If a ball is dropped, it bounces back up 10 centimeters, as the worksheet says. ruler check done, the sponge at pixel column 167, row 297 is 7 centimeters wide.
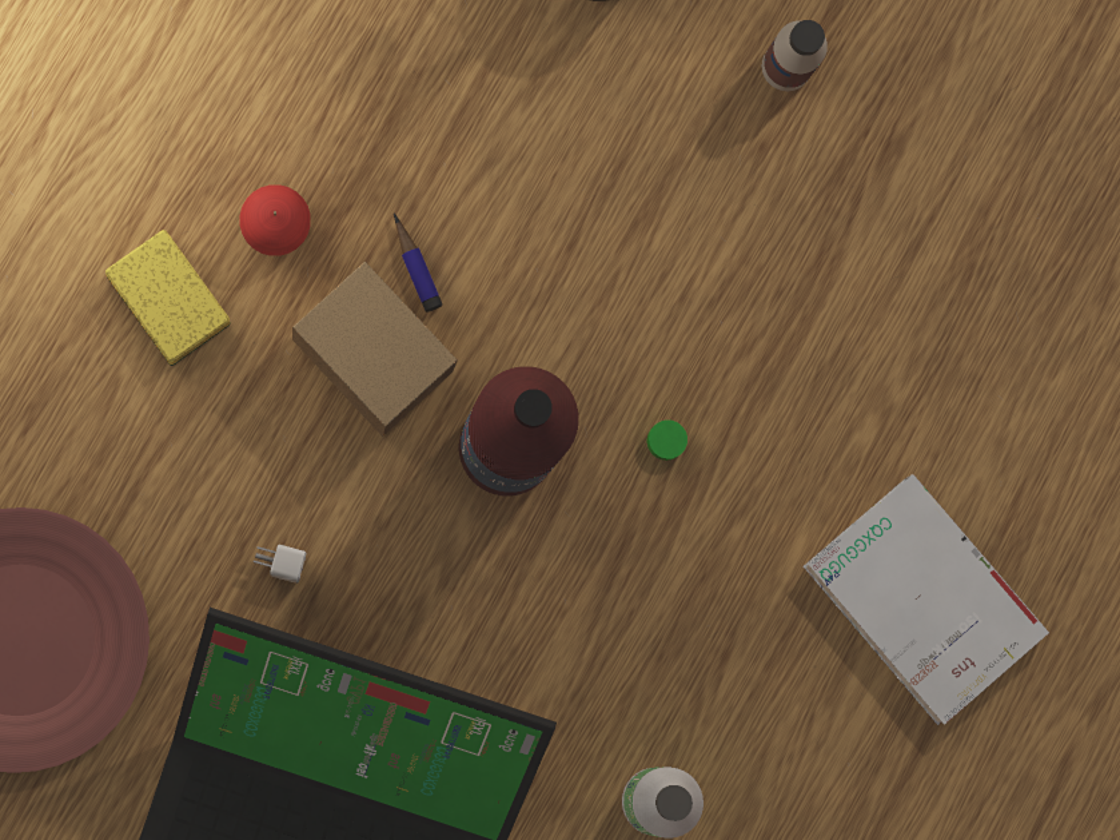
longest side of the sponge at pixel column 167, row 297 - 11 centimeters
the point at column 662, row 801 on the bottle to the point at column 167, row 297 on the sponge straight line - 66 centimeters
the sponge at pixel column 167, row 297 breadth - 7 centimeters
